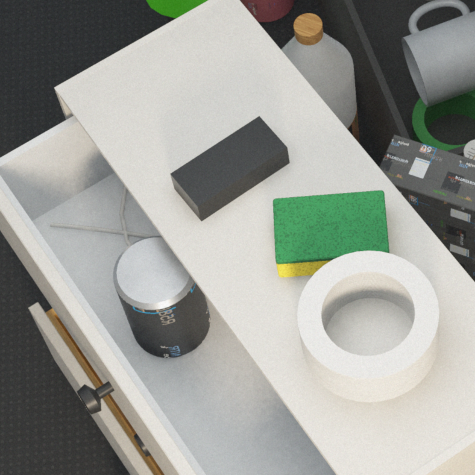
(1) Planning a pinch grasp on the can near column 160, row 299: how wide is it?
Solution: 0.07 m
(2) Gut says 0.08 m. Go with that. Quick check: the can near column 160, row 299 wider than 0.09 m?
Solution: No
